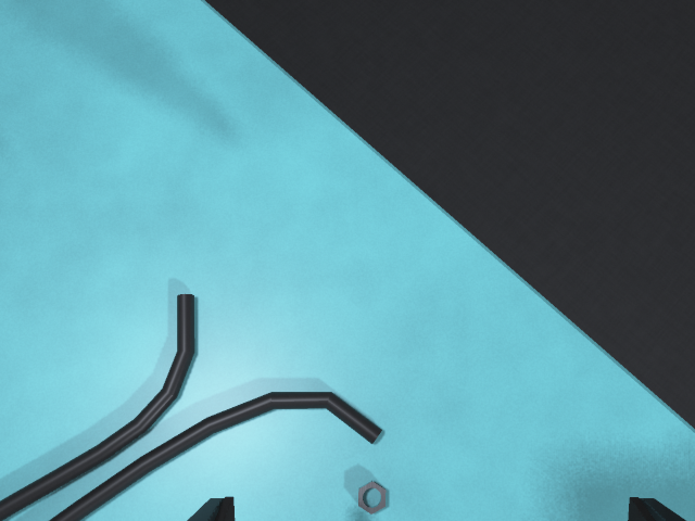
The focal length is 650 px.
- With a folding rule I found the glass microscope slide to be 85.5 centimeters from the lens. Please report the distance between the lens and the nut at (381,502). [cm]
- Looks like 22.9 centimetres.
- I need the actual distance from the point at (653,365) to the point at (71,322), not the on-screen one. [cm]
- About 94.2 centimetres, straight-line.
